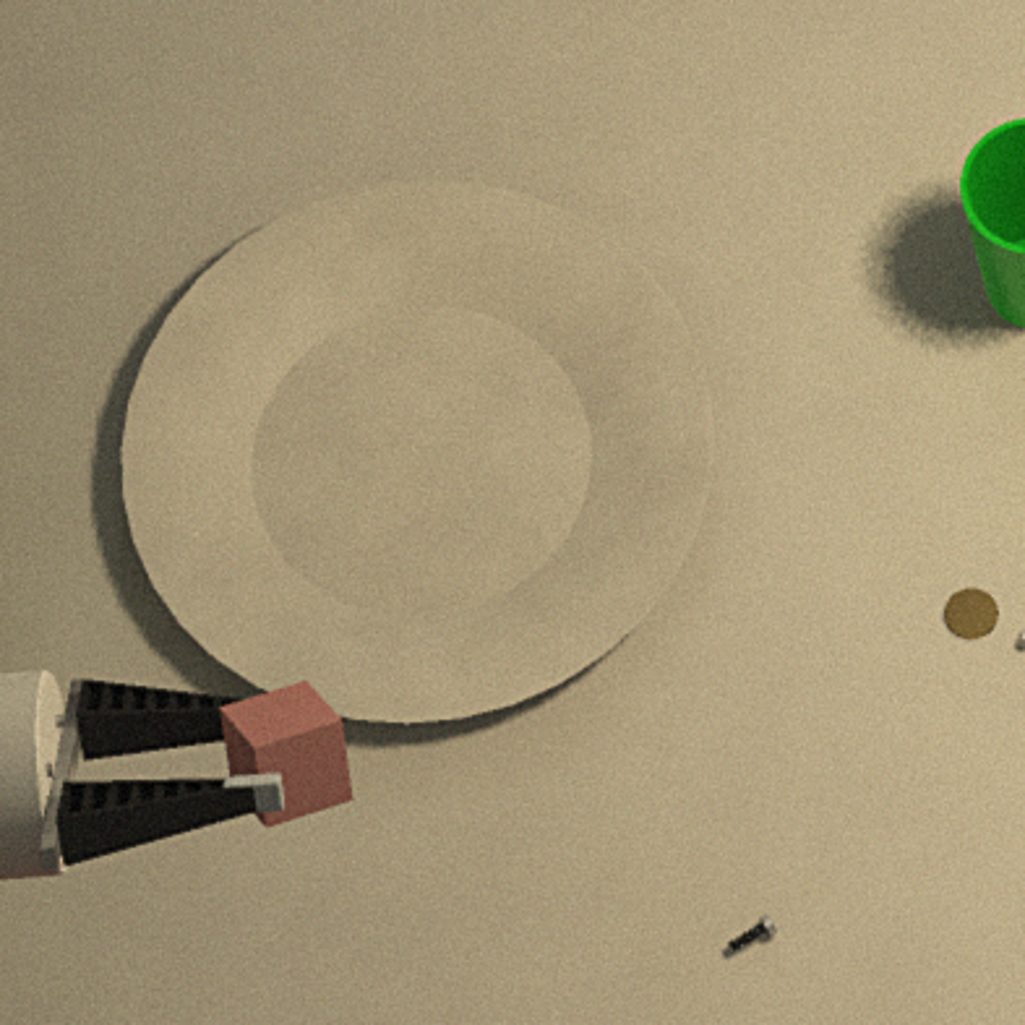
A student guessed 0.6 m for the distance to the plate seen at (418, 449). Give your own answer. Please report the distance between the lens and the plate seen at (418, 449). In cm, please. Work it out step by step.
Actual size ≈ 25.7 cm
Endpoints: (123, 451), (713, 451)
Size in pixels = 713 - 123 = 590 px
Focal length ≈ 5490 px
Distance from the camera = focal length · actual size / size in pixels = 5490 · 25.7 / 590 = 239.1 cm
